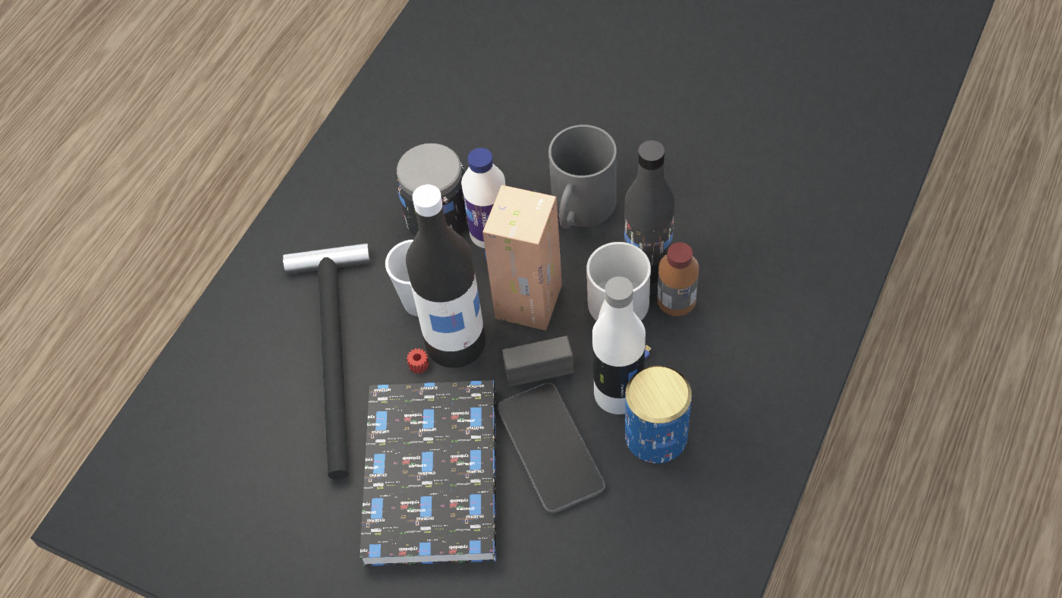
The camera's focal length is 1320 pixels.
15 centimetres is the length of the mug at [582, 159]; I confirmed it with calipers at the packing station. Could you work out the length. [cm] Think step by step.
Real span = 15.0 cm (given)
Answer: 15.0 cm
